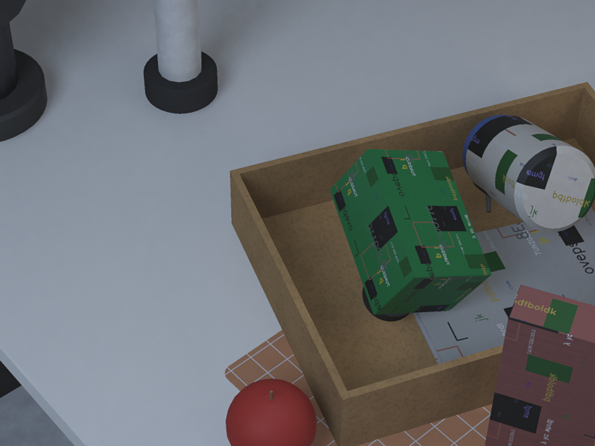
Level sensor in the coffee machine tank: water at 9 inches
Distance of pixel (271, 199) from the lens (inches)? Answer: Somewhere near 56.8 inches.
